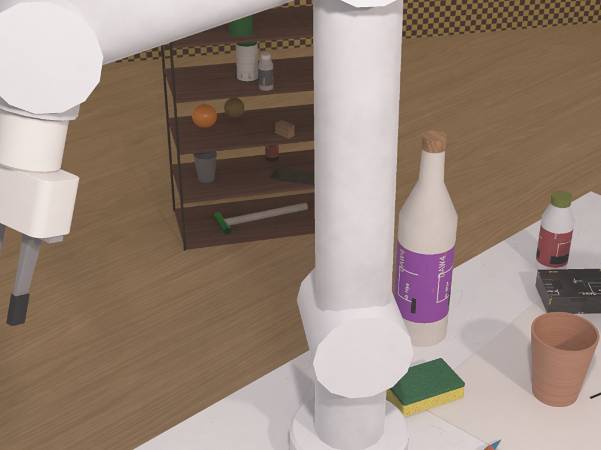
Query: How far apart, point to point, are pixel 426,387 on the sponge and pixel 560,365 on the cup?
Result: About 16.6 cm.
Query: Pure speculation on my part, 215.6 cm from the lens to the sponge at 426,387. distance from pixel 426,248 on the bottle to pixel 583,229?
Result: About 46.2 cm.
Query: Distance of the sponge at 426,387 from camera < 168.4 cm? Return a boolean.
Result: True
